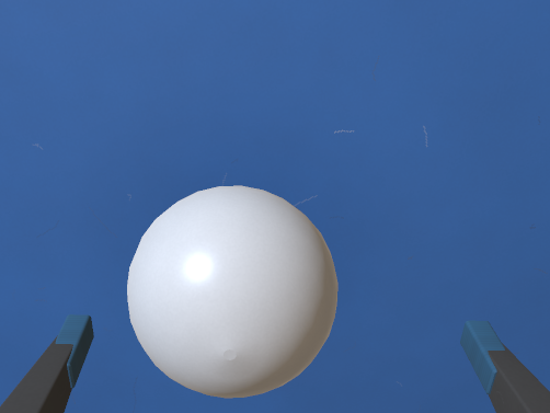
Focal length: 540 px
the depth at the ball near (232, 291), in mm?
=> 140
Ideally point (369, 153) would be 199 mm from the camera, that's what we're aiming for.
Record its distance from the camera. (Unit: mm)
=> 193
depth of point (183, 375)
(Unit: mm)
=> 150
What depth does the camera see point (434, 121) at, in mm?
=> 190
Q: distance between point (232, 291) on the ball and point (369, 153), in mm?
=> 80
